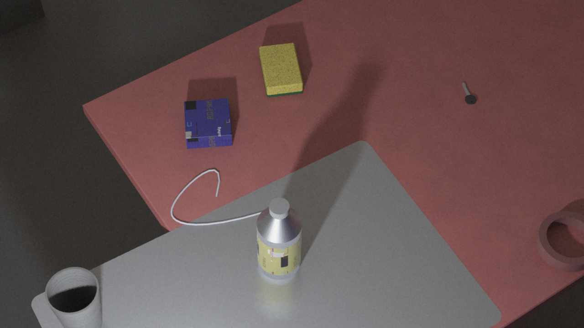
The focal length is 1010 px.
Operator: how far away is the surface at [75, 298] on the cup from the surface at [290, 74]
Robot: about 0.56 metres
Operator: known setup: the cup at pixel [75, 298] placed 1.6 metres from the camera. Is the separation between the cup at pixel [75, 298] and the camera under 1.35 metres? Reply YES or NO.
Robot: NO
